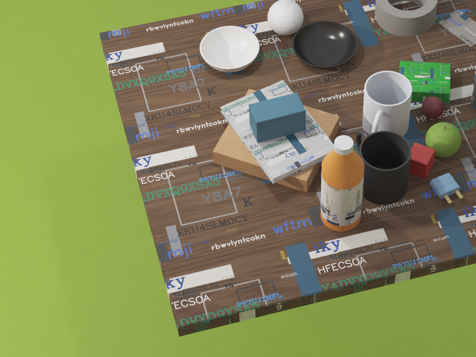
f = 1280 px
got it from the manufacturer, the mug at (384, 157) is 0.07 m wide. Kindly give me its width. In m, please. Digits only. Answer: 0.07
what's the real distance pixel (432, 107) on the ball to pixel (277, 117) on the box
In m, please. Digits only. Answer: 0.27
